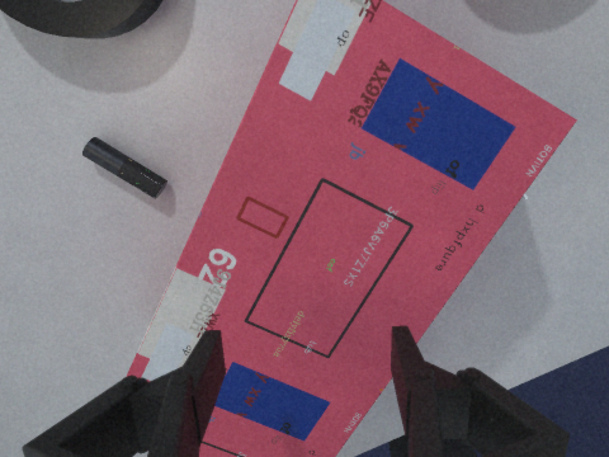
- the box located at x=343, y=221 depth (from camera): 0.198 meters
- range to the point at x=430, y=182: 0.19 meters
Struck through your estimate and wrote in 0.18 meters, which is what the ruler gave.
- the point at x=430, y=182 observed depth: 0.18 meters
